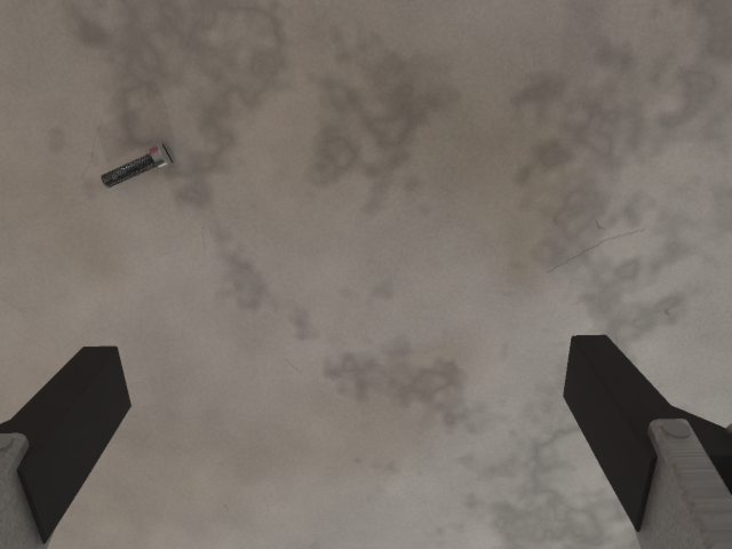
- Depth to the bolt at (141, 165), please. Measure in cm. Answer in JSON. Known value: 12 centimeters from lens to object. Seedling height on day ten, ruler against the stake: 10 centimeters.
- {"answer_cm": 12}
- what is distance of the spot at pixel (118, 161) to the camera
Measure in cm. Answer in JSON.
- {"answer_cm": 12.5}
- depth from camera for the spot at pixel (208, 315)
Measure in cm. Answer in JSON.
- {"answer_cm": 13.8}
